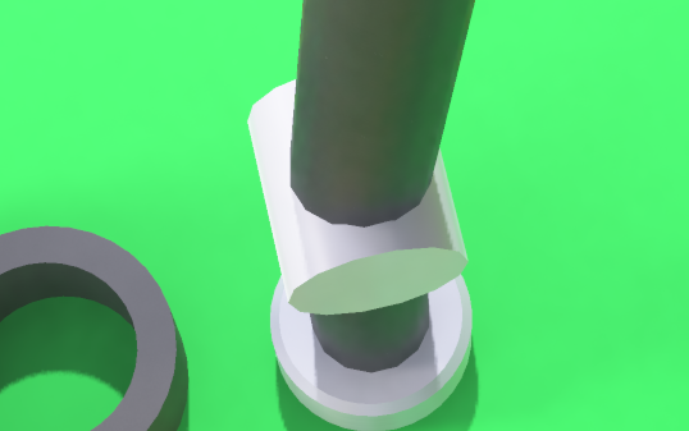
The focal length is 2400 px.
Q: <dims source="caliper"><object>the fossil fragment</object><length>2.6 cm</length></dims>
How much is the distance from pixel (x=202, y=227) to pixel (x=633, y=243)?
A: Approximately 18.4 cm.
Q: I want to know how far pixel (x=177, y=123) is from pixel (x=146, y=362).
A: approx 13 cm
